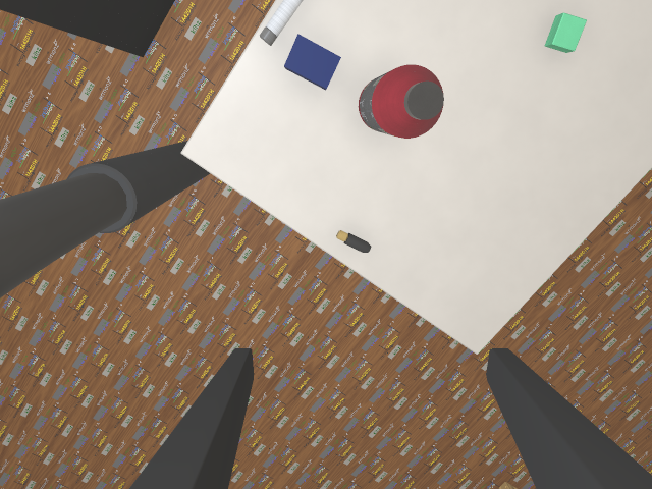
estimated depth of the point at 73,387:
141.2 cm
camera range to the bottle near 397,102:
36.5 cm
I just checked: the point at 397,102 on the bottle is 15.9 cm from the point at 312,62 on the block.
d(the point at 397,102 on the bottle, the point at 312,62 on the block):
15.9 cm
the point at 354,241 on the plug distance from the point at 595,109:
35.9 cm
